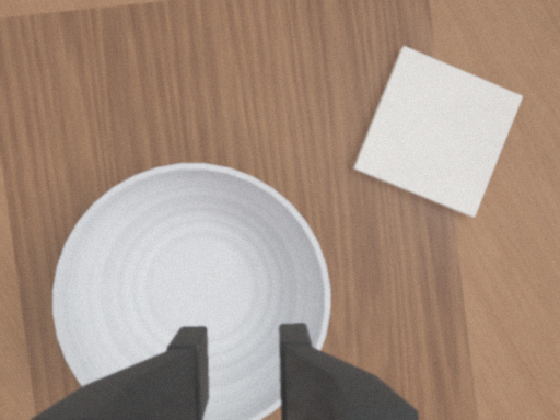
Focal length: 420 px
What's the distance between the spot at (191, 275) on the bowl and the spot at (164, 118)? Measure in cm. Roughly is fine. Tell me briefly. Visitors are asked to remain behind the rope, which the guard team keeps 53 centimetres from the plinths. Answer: I'd say 10 centimetres.
